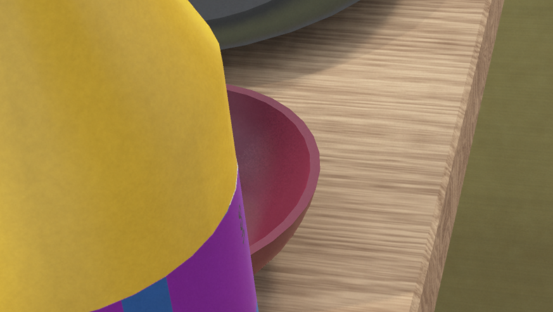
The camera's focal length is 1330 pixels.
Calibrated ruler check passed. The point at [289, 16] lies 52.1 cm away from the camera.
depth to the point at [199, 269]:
22.9 cm.
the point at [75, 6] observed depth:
20.1 cm.
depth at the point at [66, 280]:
21.2 cm.
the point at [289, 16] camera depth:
52.1 cm.
